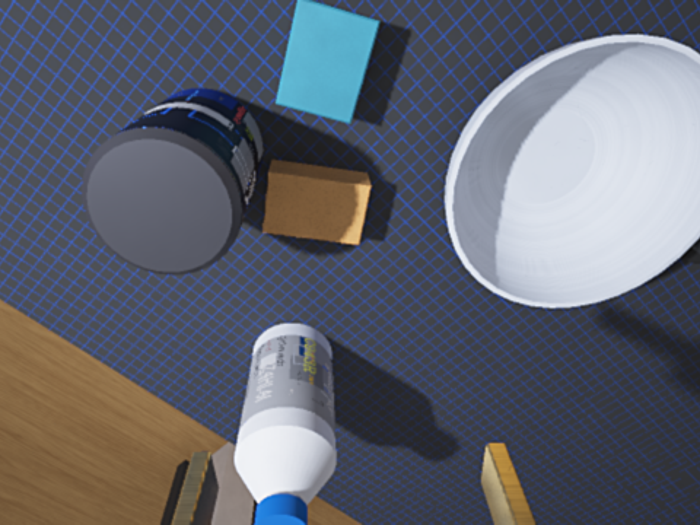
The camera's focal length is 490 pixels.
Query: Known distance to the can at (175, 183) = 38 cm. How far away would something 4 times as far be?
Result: 152 cm.
